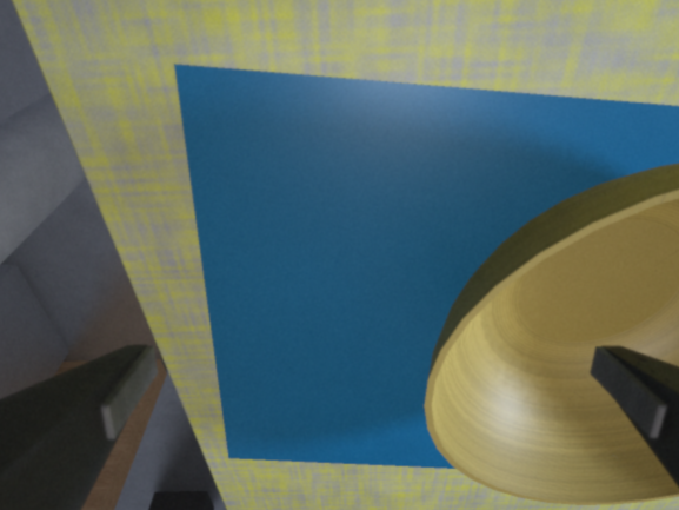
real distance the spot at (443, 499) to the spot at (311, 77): 356 mm
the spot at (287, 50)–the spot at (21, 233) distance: 351 mm
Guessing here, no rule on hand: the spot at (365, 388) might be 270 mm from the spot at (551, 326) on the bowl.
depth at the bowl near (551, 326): 247 mm
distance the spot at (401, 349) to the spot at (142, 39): 200 mm
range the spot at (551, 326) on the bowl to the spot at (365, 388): 117 mm
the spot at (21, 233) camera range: 396 mm
